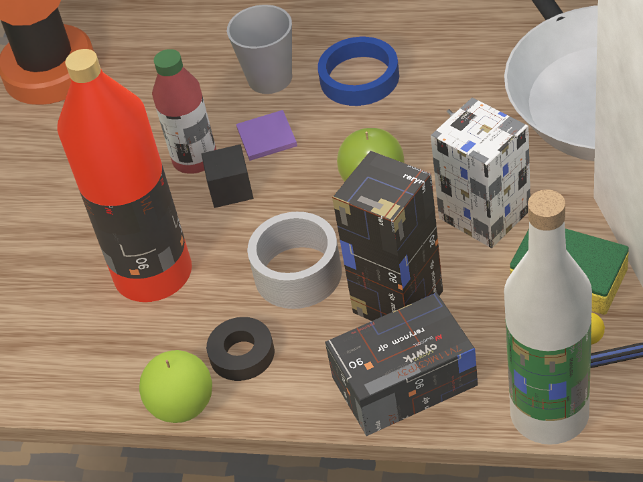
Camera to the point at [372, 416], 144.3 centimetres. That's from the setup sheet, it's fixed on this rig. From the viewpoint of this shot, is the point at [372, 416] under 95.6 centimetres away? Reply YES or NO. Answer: NO
